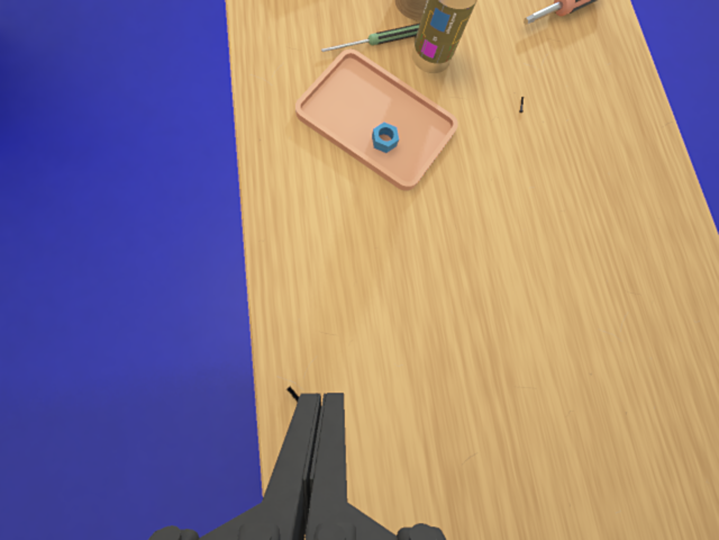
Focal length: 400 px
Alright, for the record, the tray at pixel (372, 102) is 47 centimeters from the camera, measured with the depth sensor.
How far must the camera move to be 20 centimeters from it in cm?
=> 27 centimeters
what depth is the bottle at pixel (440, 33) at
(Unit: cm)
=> 43.7 centimeters
